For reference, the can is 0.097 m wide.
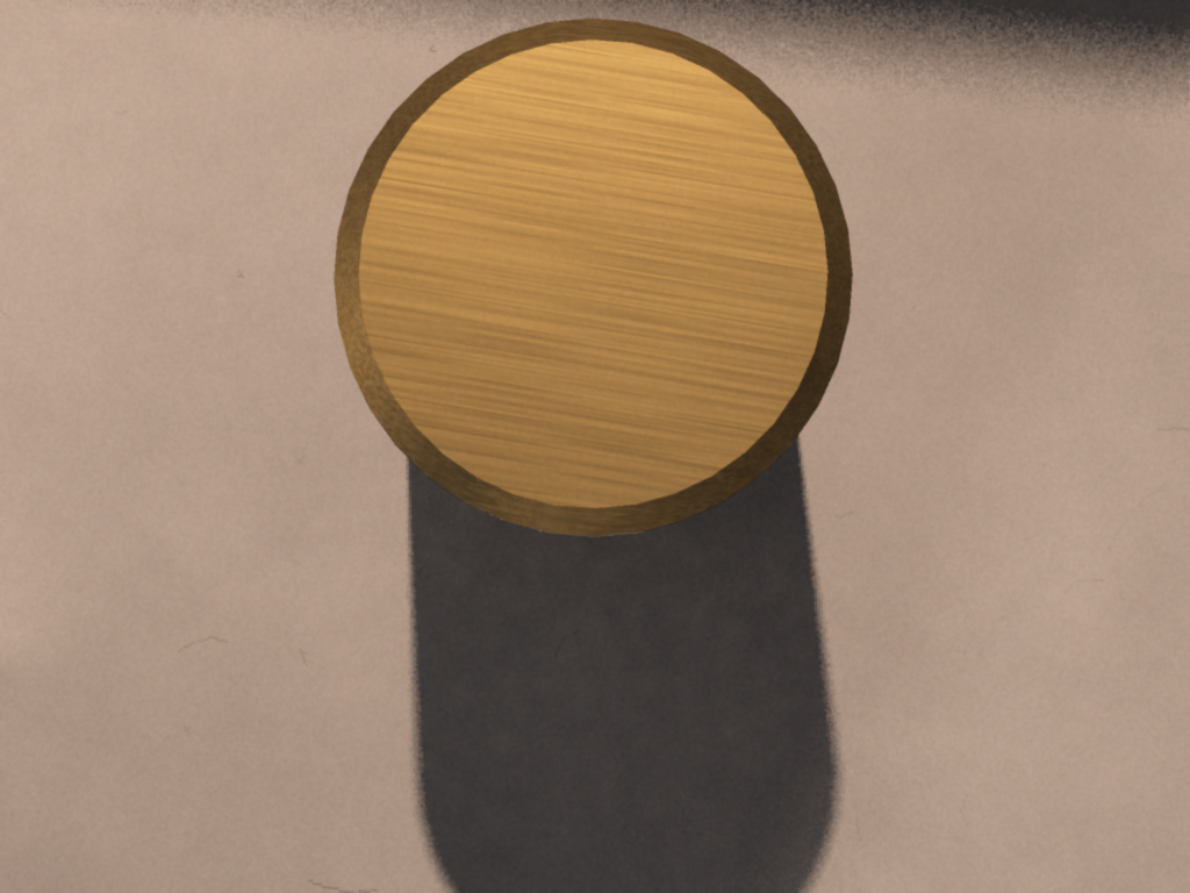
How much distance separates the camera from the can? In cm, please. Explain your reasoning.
Real span ≈ 9.7 cm (your figure)
Opposite edges: (410, 459), (775, 94)
Span in pixels = √((775 - 410)² + (459 - 94)²) = 516 px
Focal length ≈ 2040 px
Distance from the camera = focal length × real span / span in pixels = 2040 × 9.7 / 516 = 38.3 cm
